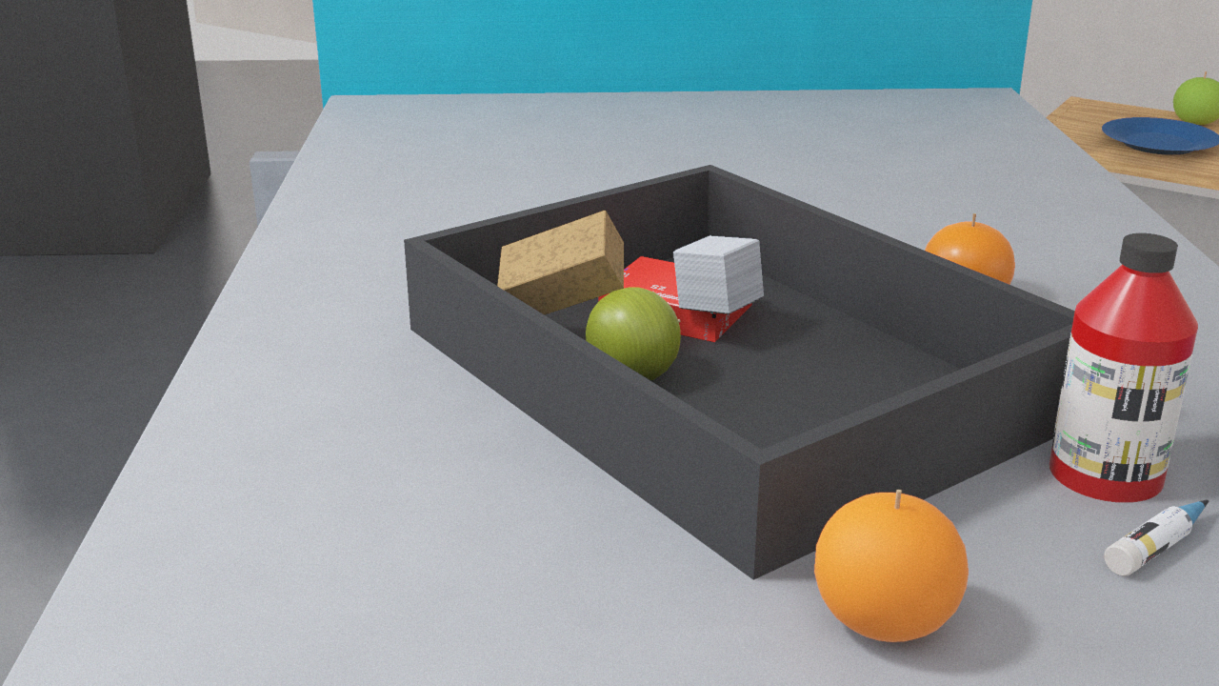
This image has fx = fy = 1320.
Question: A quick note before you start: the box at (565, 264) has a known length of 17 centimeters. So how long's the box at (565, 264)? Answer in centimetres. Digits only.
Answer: 17

